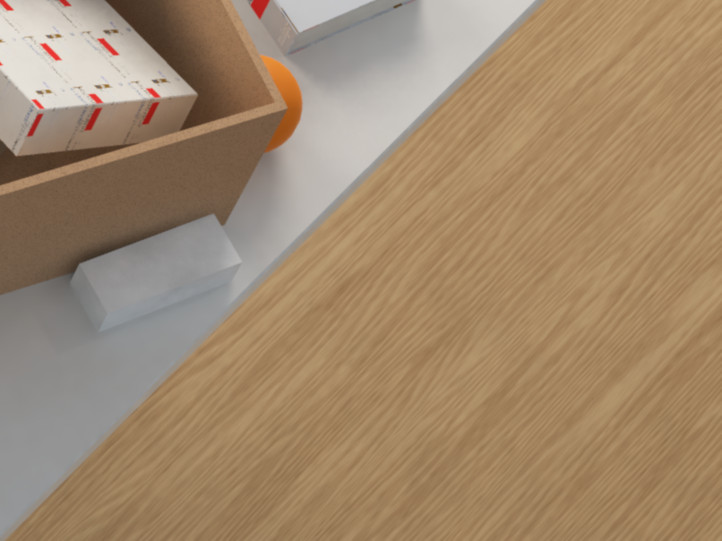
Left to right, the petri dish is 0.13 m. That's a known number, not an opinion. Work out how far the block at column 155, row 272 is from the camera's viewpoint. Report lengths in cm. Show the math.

Physical span: about 5.0 cm
Endpoints: (143, 240), (168, 304)
Span in the image = sqrt((168 - 143)^2 + (304 - 240)^2) = 69 px
Focal length: about 4690 px
Distance = focal length * physical span / span in the image = 4690 * 5.0 / 69 = 339.9 cm
